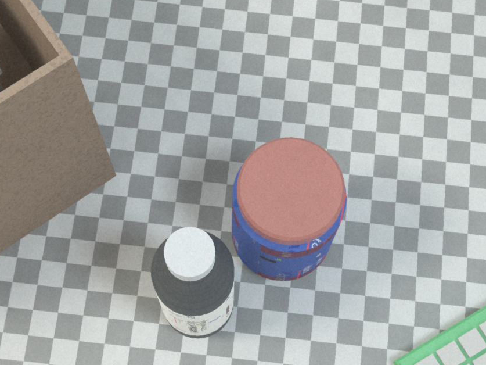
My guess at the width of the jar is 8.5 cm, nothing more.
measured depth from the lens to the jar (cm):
61.4
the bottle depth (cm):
57.1
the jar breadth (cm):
7.6
